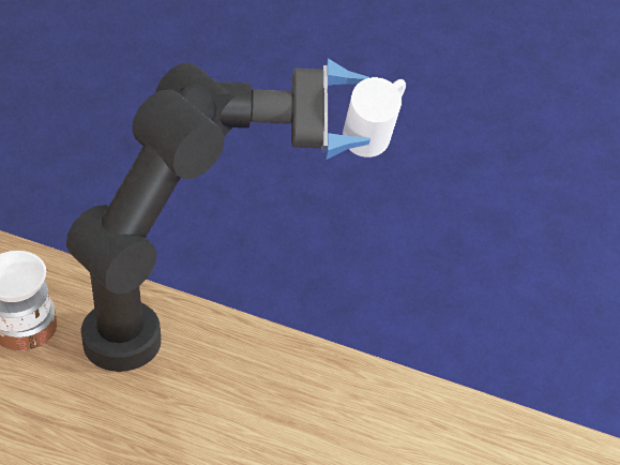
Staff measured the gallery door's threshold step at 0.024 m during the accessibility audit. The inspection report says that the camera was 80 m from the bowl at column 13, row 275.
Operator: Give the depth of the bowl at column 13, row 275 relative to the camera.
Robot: About 2.42 m, going by the photo. Is 80 m a typo?
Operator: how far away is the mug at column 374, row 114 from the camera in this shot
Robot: Looks like 2.44 m.
